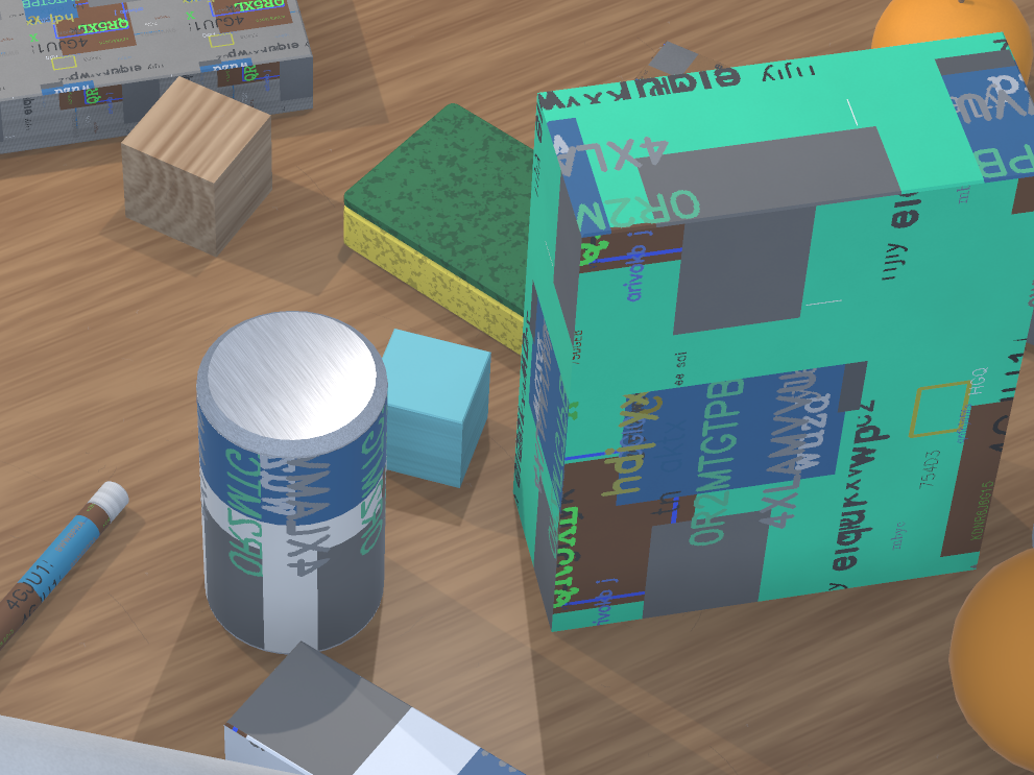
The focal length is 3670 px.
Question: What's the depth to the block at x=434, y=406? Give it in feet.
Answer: ~4.5 feet.

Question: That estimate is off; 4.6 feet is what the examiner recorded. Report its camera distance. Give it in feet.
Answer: 4.6 feet.

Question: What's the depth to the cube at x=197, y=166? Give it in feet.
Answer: ~4.9 feet.

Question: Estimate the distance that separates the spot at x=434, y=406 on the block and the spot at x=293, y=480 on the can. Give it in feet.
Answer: ~0.4 feet.

